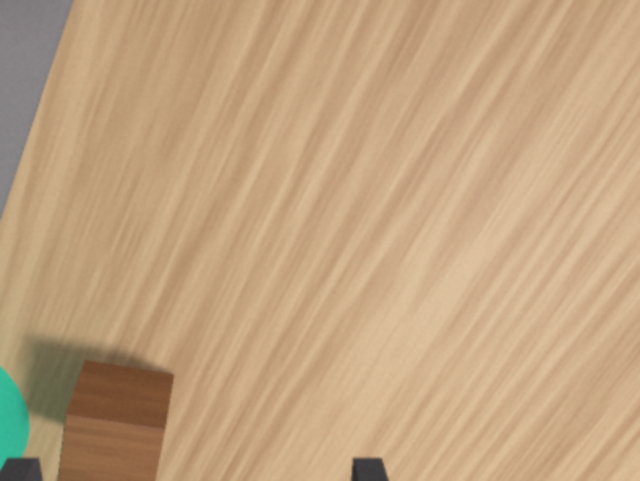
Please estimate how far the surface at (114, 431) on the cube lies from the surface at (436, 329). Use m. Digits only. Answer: 0.123
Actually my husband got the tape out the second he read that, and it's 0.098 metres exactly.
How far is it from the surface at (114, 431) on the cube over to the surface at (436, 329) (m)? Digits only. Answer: 0.098
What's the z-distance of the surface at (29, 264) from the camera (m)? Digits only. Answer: 0.193
